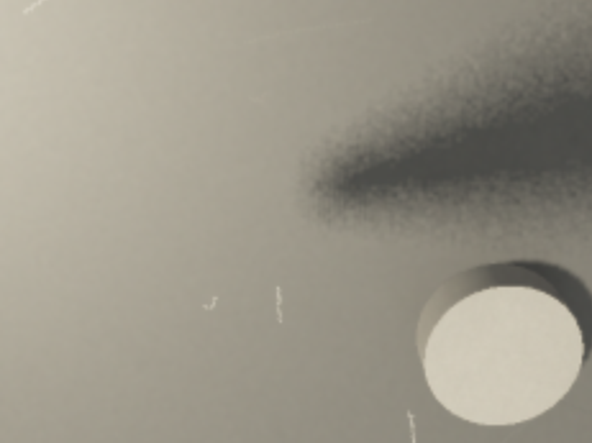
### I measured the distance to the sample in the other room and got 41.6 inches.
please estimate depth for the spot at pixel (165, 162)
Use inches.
approximately 10.2 inches

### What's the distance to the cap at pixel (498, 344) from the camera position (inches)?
approximately 10.5 inches

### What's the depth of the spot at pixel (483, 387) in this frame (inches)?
approximately 10.6 inches

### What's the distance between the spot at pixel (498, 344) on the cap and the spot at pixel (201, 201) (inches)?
approximately 2.9 inches

